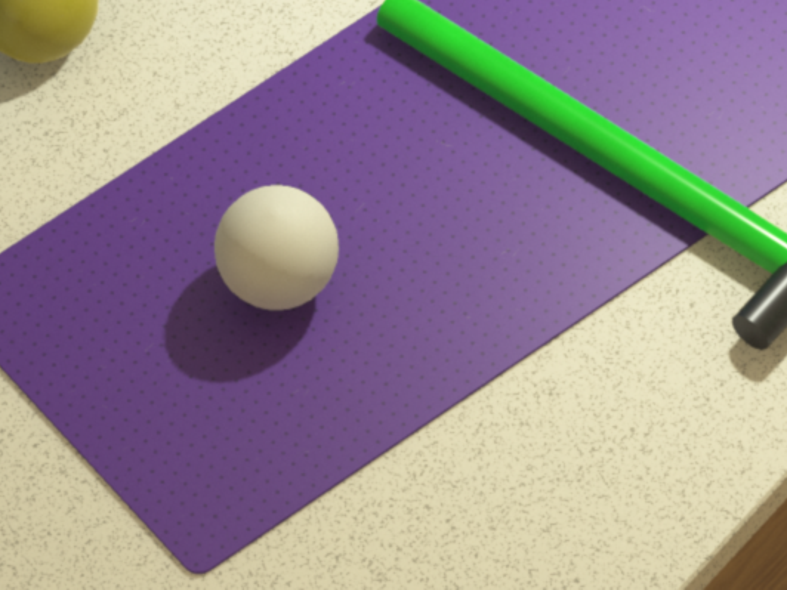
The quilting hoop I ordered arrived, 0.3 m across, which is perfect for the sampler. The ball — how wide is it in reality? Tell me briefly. Somewhere near 0.07 m.
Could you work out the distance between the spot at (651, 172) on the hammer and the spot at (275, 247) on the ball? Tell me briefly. Approximately 0.24 m.
